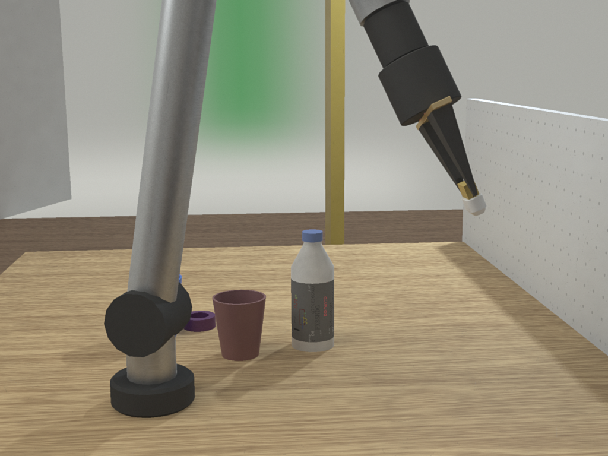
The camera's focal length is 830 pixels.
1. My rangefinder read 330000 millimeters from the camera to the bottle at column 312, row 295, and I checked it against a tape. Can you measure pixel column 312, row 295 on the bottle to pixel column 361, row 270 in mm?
499 millimeters.
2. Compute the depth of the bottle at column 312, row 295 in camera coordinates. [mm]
That 330000 millimeters doesn't fit this picture. I'd estimate 1195 millimeters.
